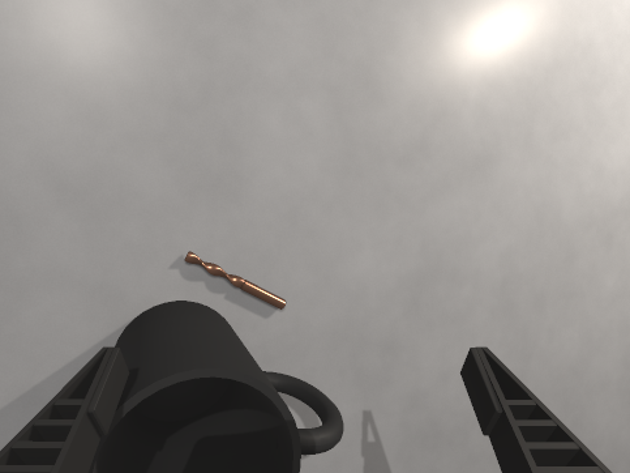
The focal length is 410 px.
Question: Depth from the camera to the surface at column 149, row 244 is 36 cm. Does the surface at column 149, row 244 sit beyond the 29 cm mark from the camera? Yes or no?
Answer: yes

